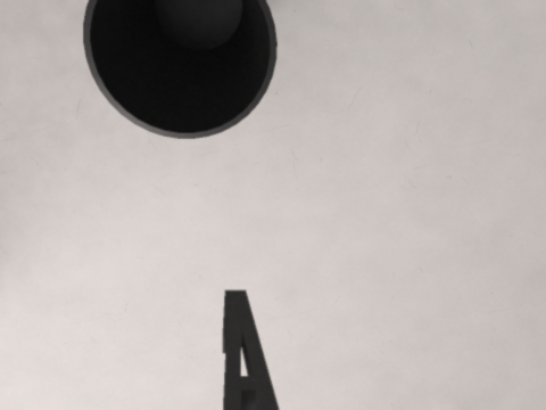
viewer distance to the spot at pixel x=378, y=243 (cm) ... 39.6
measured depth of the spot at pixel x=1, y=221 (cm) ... 36.6
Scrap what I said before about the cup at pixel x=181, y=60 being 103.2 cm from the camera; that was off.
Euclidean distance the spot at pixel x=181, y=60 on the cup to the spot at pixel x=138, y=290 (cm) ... 21.9
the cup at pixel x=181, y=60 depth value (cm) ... 28.1
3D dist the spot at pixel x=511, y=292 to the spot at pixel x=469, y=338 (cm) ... 6.4
